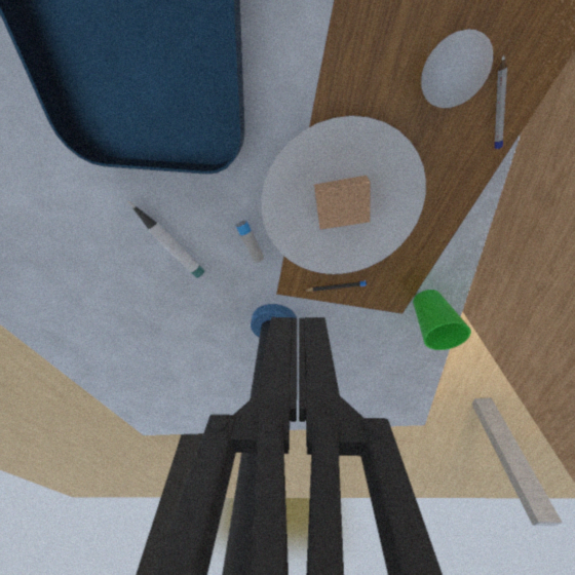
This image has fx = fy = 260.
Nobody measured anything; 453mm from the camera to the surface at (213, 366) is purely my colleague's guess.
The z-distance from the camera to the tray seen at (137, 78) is 284mm.
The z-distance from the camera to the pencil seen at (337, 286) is 451mm.
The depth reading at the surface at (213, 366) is 635mm.
